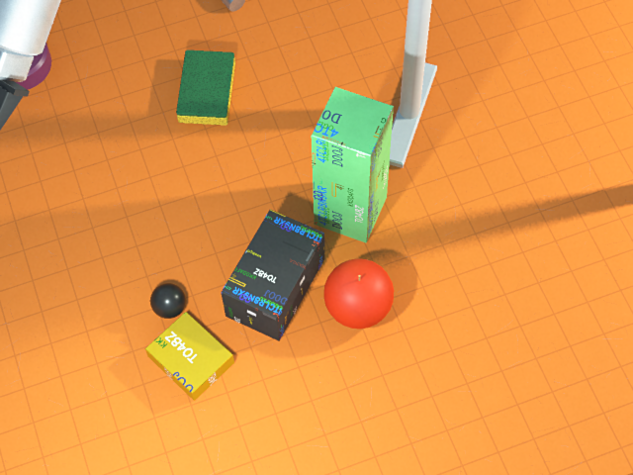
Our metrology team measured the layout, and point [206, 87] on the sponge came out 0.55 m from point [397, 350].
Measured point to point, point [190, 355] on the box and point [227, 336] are 0.08 m apart.
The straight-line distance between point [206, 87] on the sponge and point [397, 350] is 0.55 m.
